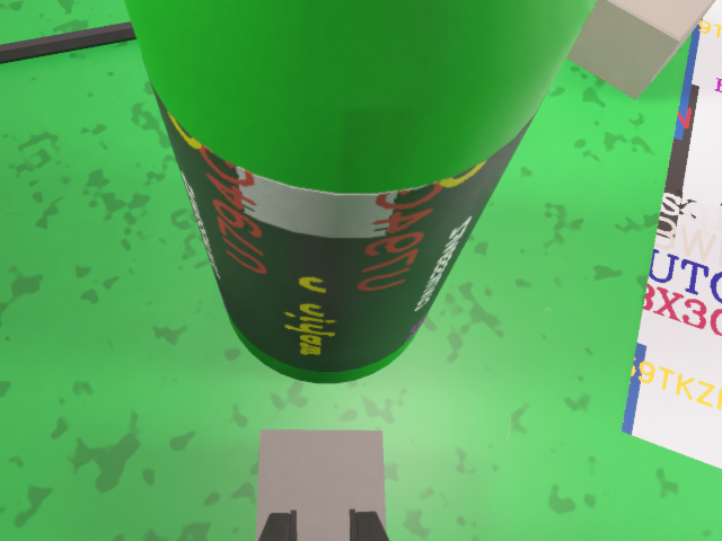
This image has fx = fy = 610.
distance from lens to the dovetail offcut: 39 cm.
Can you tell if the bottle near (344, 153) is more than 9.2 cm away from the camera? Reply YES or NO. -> NO
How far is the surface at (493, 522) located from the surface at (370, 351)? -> 6.4 cm
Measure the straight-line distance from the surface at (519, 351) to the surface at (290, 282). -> 10.8 cm
